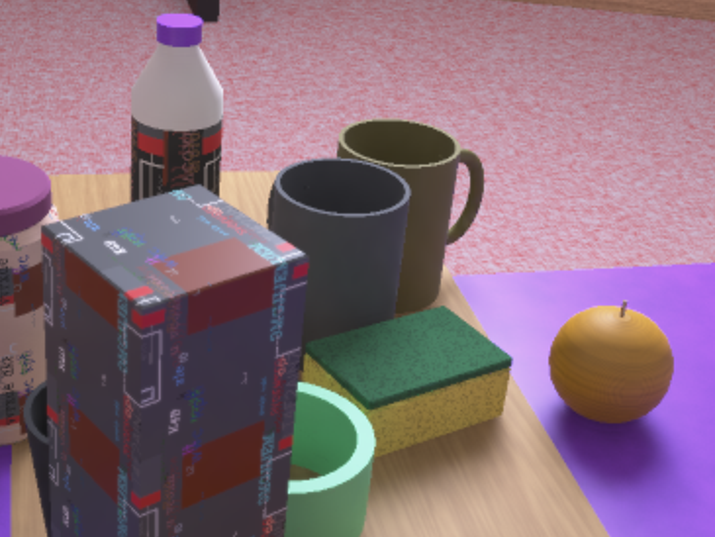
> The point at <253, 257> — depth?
0.429 m.
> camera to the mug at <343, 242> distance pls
0.699 m.
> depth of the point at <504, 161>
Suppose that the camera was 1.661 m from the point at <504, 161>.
1.661 m.
